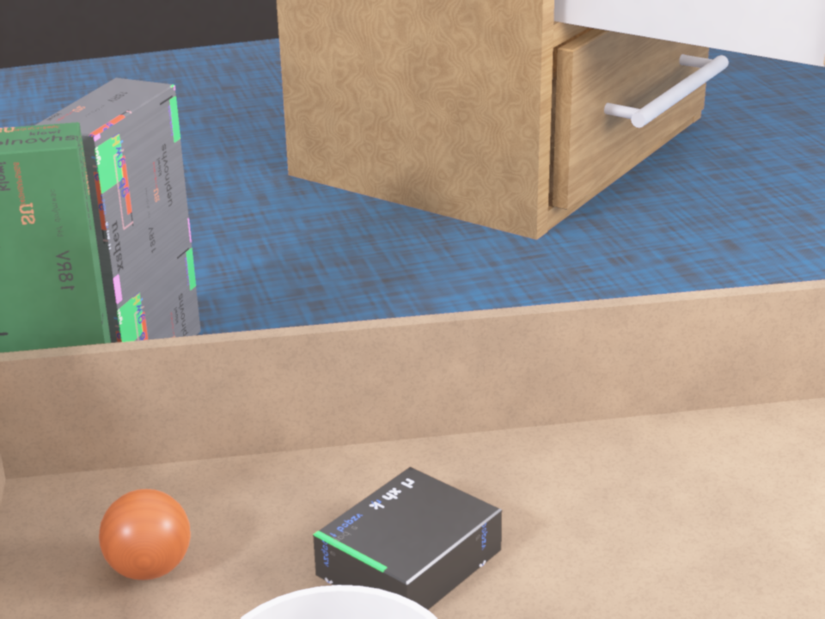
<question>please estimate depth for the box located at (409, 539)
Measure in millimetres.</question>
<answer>644 millimetres</answer>
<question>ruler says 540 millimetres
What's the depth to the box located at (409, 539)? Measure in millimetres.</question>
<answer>540 millimetres</answer>
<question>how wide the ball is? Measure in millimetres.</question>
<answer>35 millimetres</answer>
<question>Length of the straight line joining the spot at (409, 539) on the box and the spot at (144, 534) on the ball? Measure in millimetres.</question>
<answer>103 millimetres</answer>
